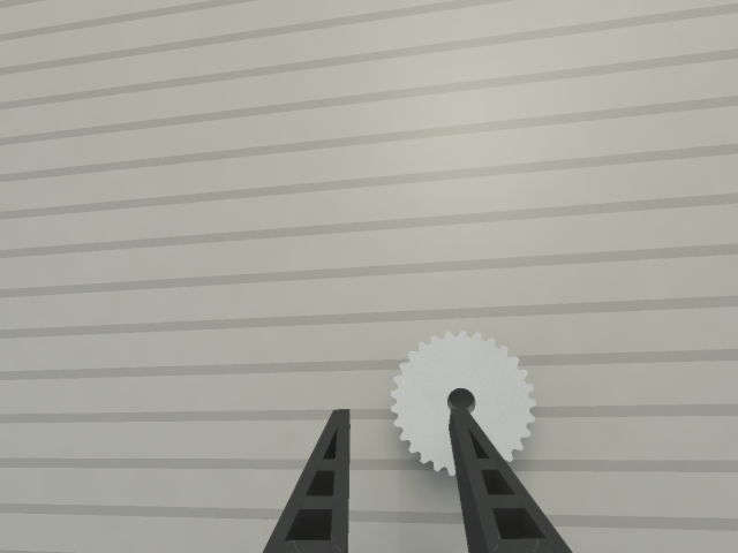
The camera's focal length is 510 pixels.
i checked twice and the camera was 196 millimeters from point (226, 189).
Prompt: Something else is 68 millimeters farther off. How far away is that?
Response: 264 millimeters.

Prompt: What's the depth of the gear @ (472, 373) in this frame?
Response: 150 millimeters.

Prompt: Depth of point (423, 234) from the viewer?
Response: 180 millimeters.

